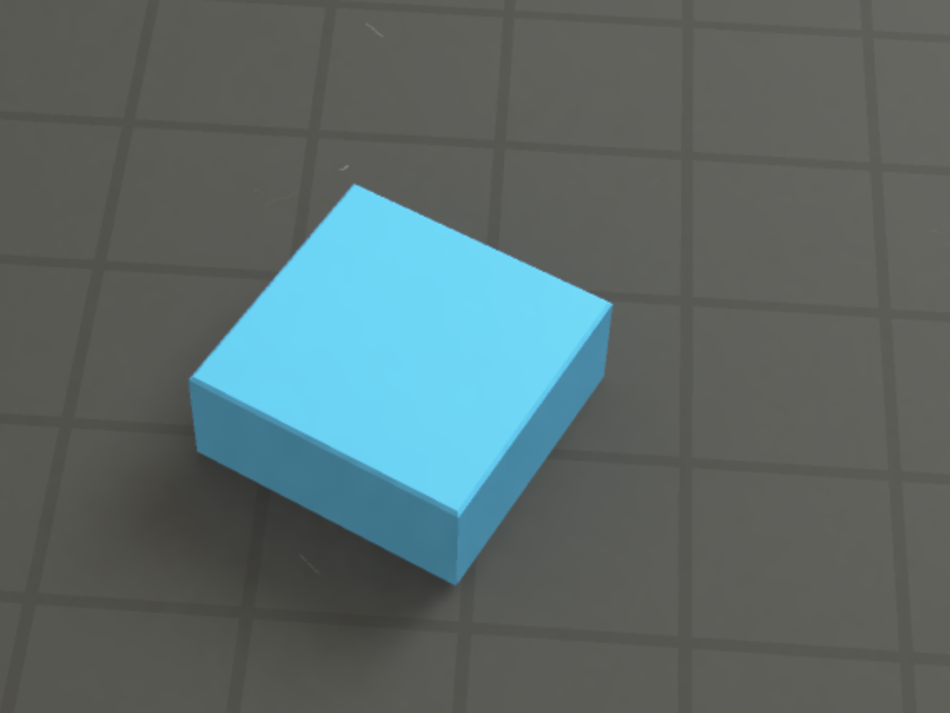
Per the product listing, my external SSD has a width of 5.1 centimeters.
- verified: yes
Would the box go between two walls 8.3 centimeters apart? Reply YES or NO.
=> YES.
